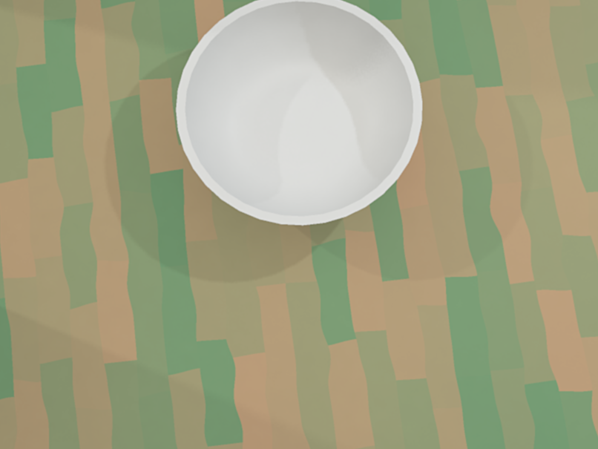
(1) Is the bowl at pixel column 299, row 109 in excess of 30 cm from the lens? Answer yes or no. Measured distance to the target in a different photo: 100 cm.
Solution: yes
